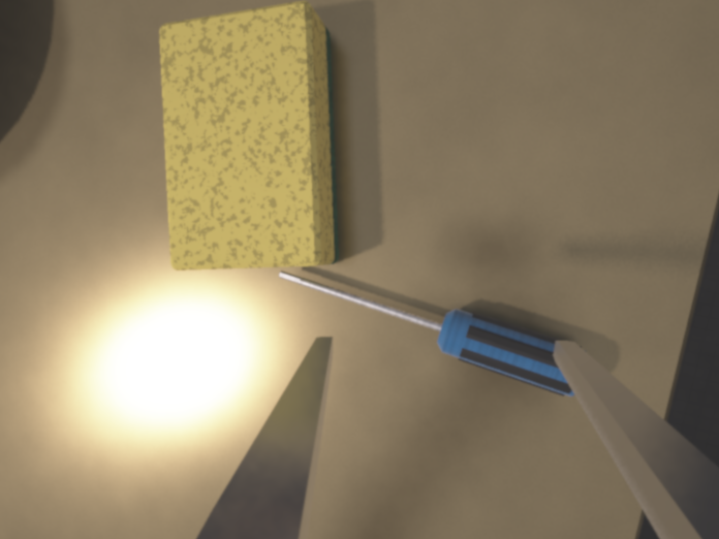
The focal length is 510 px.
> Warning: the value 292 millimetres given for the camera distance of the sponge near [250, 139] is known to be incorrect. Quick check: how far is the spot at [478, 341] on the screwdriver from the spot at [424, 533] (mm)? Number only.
95
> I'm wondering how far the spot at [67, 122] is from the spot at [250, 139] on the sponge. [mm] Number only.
121
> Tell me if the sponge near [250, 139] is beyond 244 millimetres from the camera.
no
